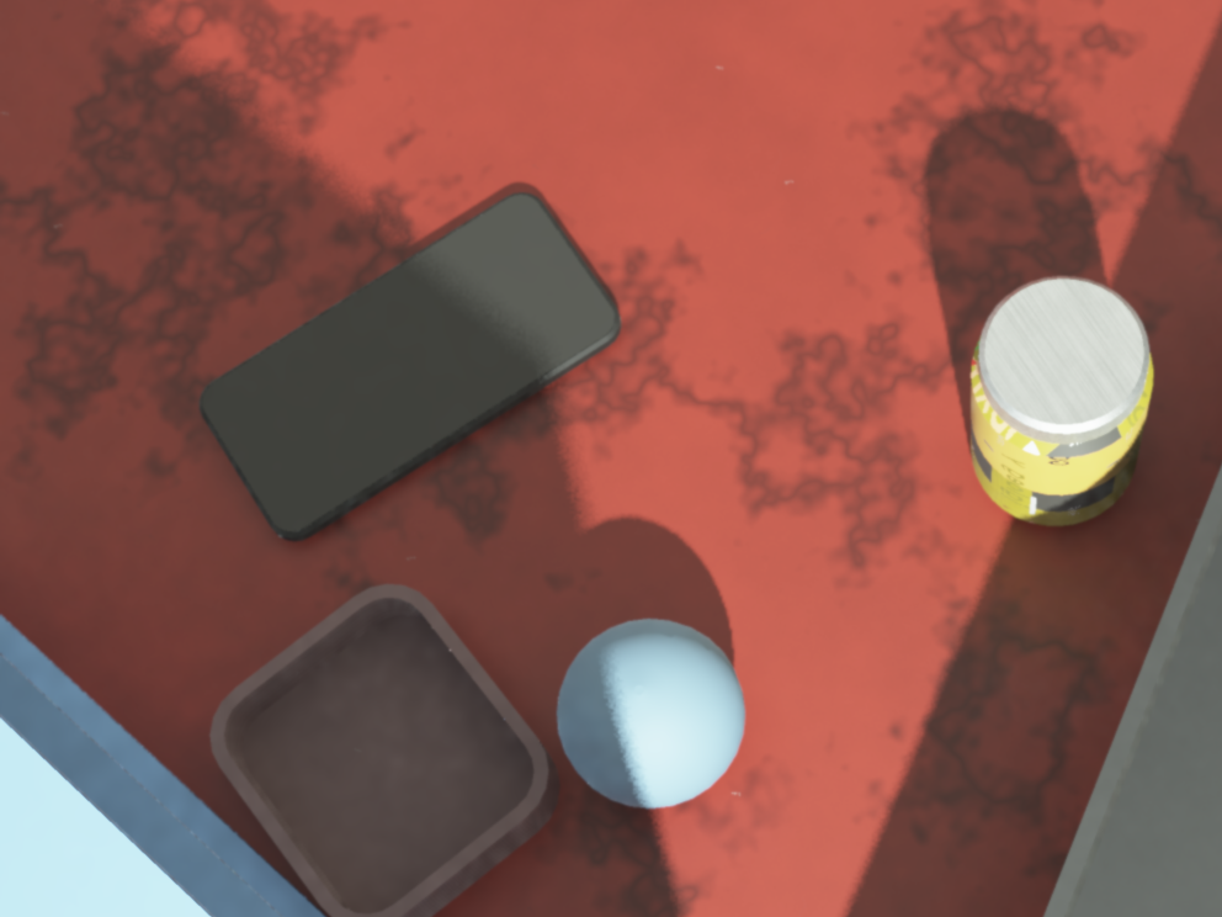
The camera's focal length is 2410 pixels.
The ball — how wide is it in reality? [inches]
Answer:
2.6 inches.
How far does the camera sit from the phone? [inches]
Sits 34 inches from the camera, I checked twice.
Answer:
34 inches.
